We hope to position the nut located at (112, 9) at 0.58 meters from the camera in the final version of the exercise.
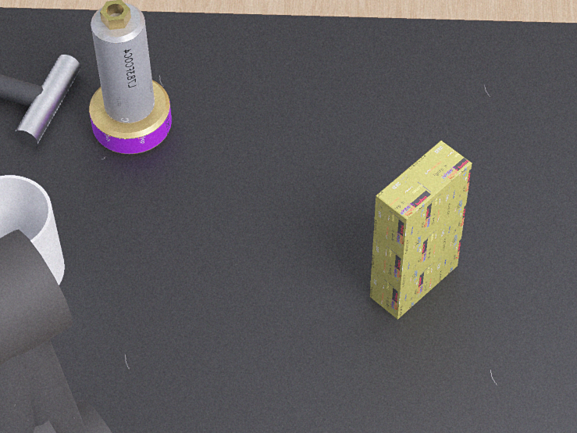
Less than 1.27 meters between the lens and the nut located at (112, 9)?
No
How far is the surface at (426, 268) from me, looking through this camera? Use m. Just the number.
1.56
